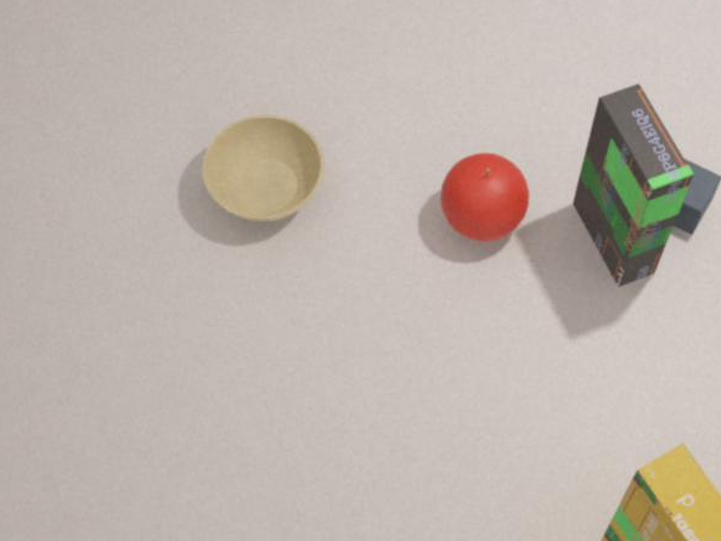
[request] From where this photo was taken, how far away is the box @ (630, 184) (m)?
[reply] 1.112
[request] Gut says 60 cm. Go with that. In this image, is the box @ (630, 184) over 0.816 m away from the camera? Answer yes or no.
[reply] Yes.
